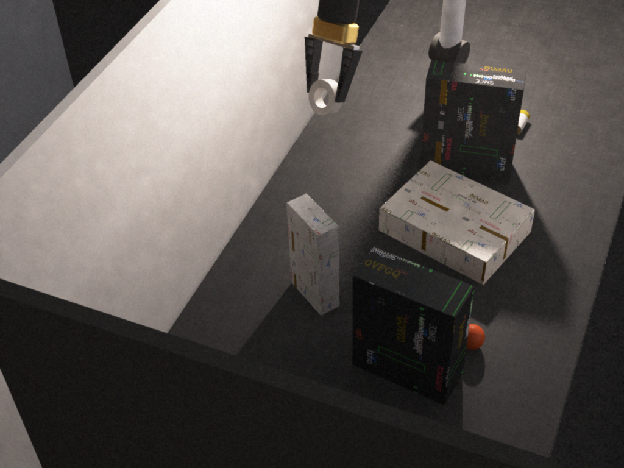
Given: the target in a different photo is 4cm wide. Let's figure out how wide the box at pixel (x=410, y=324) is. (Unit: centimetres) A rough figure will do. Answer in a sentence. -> My estimate is 18cm.
